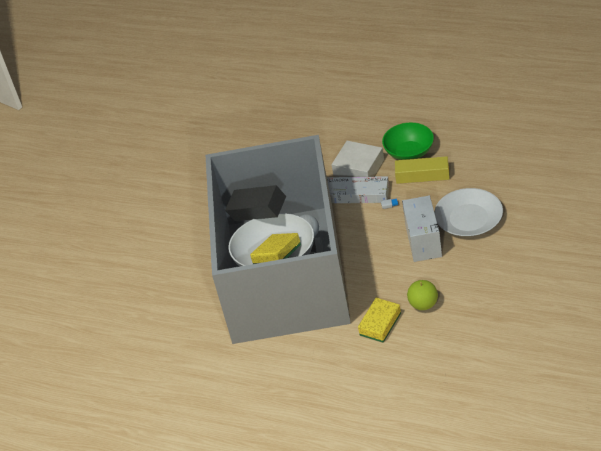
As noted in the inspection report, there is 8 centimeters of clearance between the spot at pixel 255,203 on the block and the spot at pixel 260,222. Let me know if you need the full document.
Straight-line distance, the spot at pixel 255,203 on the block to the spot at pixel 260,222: 8 centimeters.
